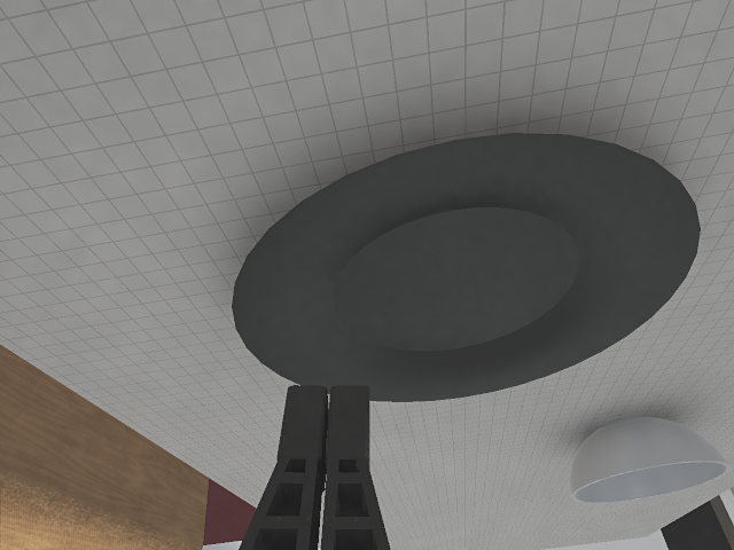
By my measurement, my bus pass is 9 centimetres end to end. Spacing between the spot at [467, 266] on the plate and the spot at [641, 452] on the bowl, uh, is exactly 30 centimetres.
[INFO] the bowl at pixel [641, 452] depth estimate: 44 centimetres
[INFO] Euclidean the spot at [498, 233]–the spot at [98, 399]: 29 centimetres
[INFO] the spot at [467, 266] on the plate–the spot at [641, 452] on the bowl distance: 30 centimetres
